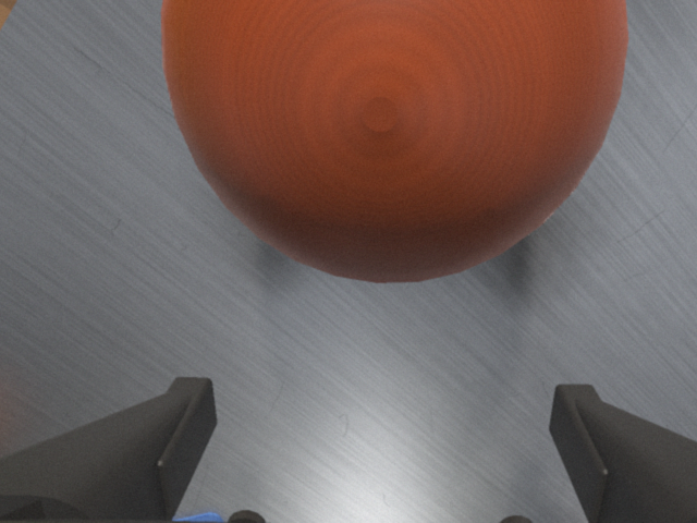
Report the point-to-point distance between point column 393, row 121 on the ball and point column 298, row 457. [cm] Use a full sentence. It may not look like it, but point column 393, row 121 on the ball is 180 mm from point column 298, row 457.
Going straight from point column 393, row 121 on the ball to point column 298, row 457 covers 18 centimeters.
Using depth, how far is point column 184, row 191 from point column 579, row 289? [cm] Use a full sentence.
Taking depth into account, point column 184, row 191 and point column 579, row 289 are 13 centimeters apart.
